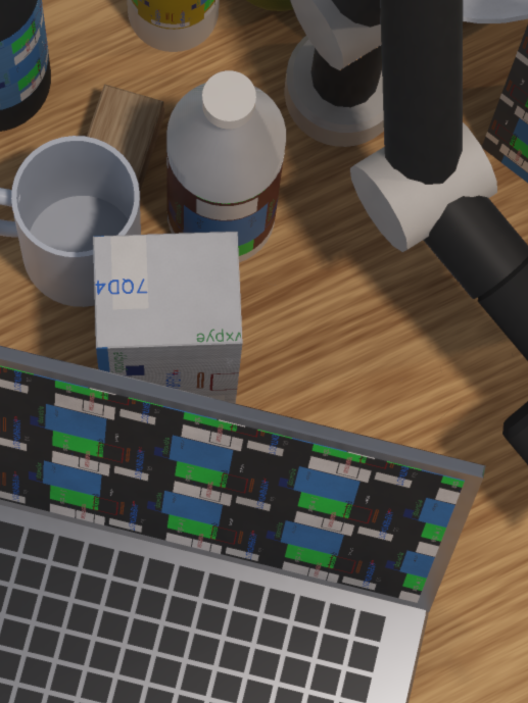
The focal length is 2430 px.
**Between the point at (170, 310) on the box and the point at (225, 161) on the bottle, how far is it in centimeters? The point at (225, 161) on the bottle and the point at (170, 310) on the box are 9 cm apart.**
9 cm

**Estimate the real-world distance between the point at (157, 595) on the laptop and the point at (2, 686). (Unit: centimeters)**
11 cm

